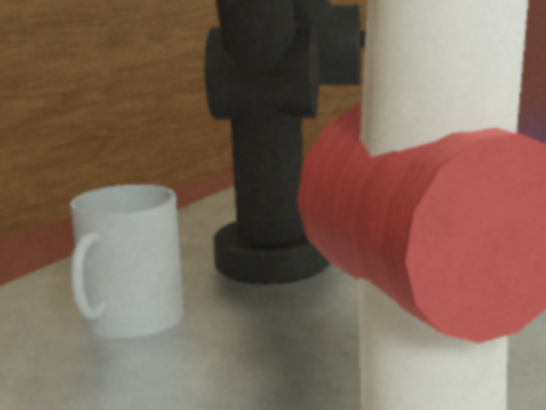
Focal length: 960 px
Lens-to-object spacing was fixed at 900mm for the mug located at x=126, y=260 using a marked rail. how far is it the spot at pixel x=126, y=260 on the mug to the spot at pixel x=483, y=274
about 467mm
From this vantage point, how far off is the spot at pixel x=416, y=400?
about 546mm
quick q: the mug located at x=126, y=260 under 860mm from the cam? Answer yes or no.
no
